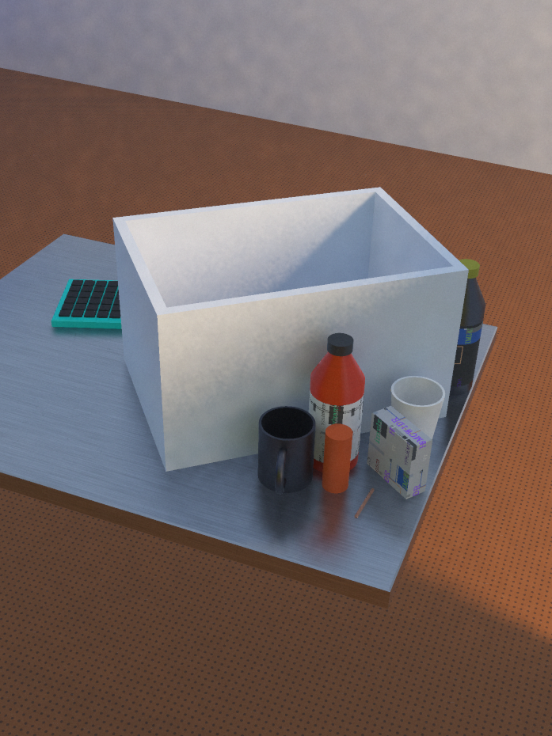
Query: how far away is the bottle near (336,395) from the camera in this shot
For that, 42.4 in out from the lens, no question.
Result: 42.4 in
